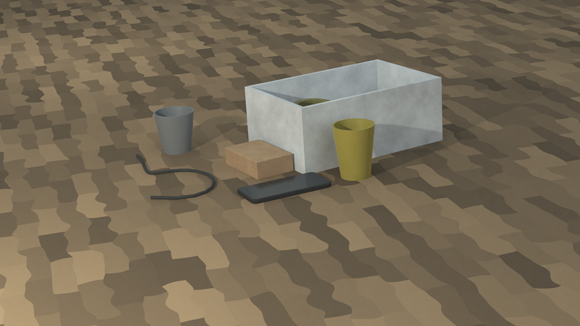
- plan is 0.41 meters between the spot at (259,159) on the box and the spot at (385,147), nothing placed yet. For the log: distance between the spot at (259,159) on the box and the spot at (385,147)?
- A string stretched from the spot at (259,159) on the box to the spot at (385,147) would measure 0.24 meters.
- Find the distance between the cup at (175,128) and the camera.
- Seen from the camera, the cup at (175,128) lies at a depth of 2.08 meters.
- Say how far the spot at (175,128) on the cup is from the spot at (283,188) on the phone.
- The Euclidean distance from the spot at (175,128) on the cup to the spot at (283,188) on the phone measures 0.31 meters.
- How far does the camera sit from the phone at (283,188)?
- The depth of the phone at (283,188) is 1.87 meters.
